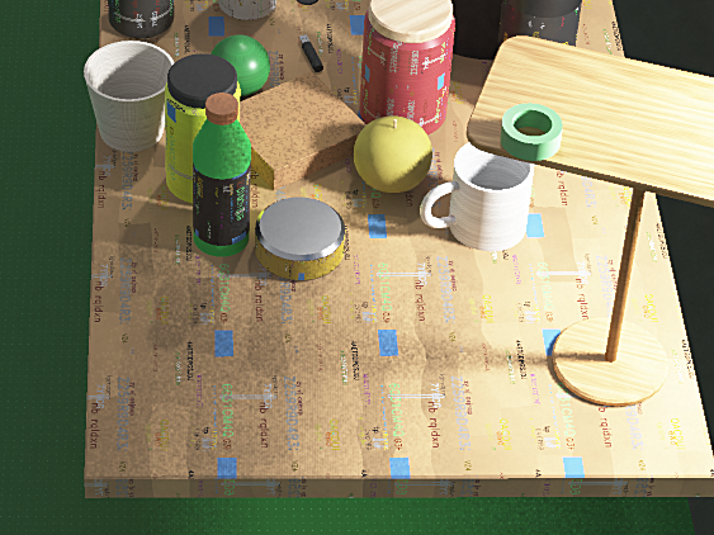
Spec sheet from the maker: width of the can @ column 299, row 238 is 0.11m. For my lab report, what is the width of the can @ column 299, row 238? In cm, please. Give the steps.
Physical span ≈ 11.0 cm (as stated)
Answer: 11.0 cm
